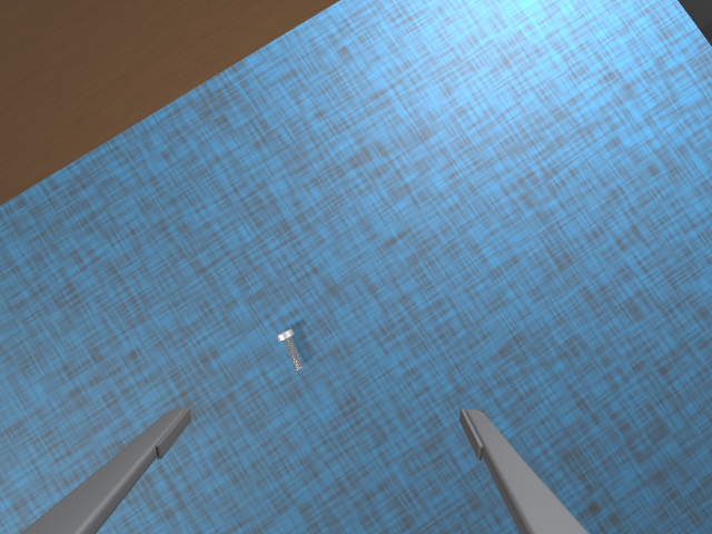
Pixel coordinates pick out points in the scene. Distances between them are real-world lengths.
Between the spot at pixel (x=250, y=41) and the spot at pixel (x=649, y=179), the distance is 59.7 inches.
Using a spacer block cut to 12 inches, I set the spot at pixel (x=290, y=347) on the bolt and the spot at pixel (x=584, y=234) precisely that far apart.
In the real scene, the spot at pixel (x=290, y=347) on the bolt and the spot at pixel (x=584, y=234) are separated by 12 inches, point to point.
